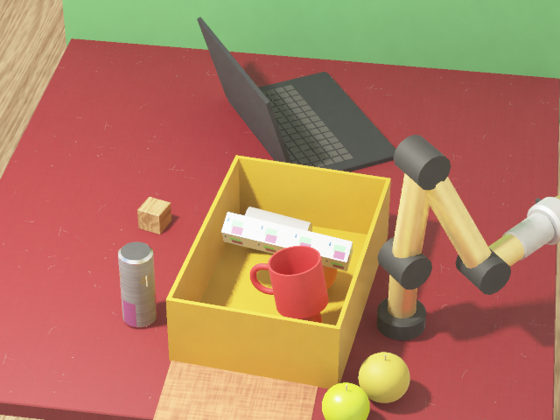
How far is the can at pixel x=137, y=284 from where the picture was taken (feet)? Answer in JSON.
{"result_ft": 7.8}
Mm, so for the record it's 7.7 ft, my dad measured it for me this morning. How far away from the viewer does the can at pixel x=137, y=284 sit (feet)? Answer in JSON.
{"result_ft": 7.7}
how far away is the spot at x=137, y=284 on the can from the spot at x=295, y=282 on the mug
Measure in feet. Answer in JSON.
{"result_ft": 0.8}
